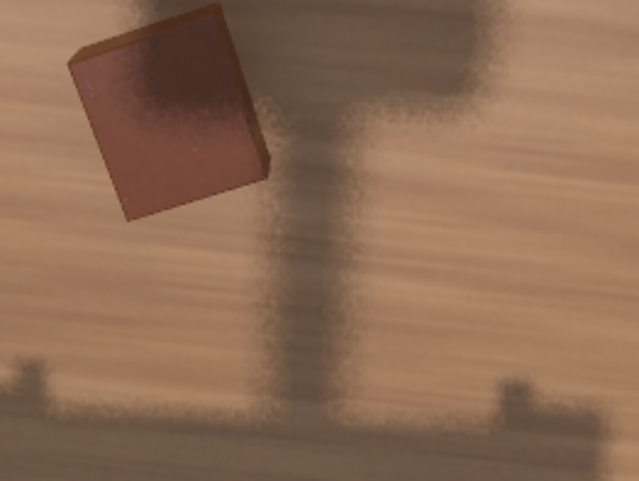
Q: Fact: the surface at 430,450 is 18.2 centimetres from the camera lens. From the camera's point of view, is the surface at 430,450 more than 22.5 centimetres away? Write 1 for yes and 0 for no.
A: 0
